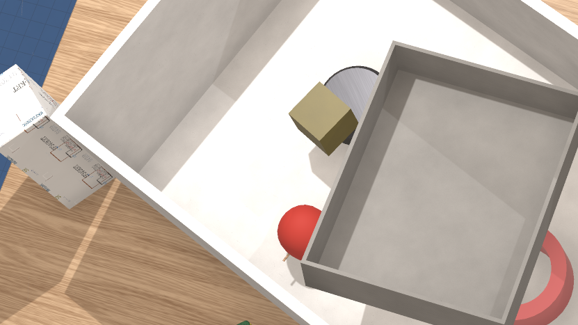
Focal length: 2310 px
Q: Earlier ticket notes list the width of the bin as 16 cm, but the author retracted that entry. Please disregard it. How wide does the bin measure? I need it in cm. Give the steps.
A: Depth ≈ 239.6 cm
Opposite edges: (346, 153), (548, 227)
Size in the image = √((548 − 346)² + (227 − 153)²) = 215 px
Physical size = depth × size in the image / focal length = 239.6 × 215 / 2310 = 22.3 cm
